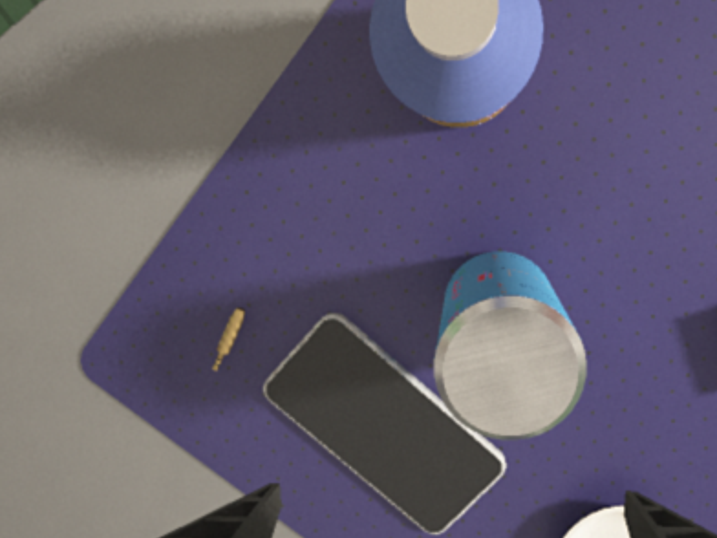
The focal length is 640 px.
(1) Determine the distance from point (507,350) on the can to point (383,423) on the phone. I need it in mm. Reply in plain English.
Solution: Roughly 160 mm in a straight line.
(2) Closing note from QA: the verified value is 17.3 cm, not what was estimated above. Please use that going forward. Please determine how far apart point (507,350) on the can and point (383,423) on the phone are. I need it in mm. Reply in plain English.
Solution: That's given as 173 mm.
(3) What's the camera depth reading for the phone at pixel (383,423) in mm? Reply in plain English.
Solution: The depth is 440 mm.
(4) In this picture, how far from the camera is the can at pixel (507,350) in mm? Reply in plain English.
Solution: 289 mm.
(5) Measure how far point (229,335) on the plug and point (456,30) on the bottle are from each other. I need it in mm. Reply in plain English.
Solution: I get 283 mm.
